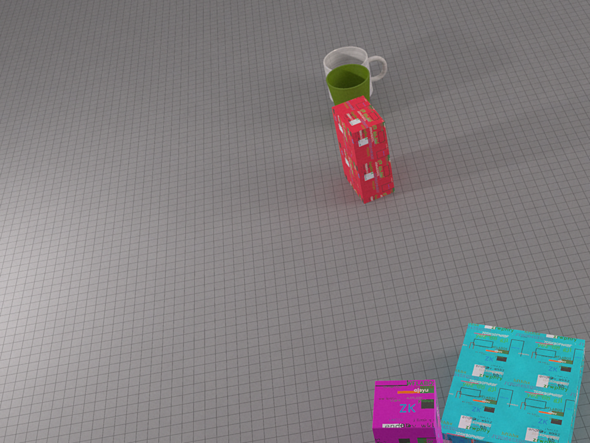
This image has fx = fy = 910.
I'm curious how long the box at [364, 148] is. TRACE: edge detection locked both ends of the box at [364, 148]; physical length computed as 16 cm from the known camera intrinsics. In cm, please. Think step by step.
Physical span ~ 16.0 cm (given)
No estimate is needed, so the answer is 16.0 cm.
